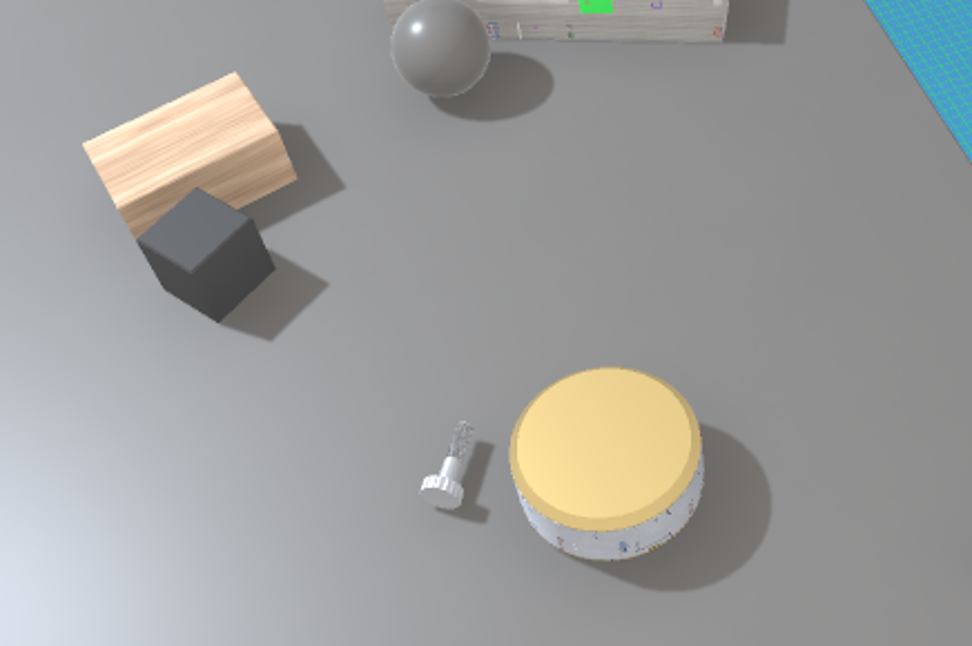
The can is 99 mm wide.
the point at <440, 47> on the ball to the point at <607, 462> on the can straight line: 342 mm
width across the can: 99 mm
